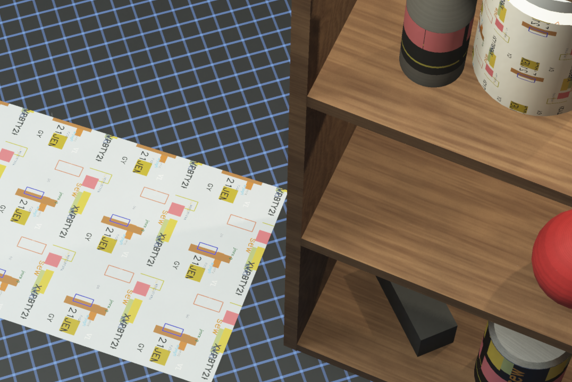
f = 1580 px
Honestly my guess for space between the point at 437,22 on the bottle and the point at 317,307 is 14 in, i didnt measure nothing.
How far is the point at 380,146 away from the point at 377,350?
Approx. 8.7 in.

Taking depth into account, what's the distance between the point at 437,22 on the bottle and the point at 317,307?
Approx. 19 in.

